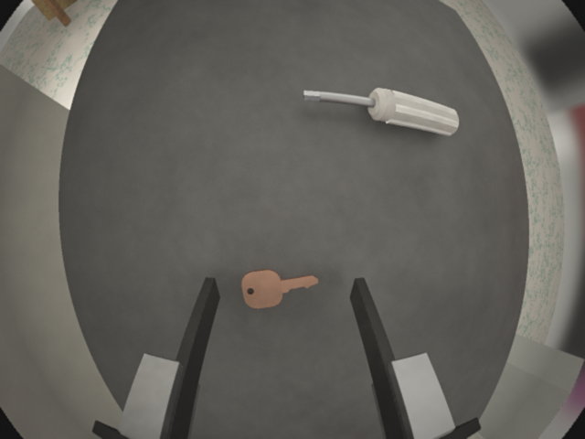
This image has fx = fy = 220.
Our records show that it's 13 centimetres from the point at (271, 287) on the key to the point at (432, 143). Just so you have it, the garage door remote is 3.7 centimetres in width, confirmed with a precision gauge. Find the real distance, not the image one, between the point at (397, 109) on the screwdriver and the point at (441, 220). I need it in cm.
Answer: approximately 7.3 centimetres
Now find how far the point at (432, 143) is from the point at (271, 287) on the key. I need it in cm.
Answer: 13 centimetres
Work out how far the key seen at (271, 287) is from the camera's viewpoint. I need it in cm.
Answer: approximately 9.5 centimetres
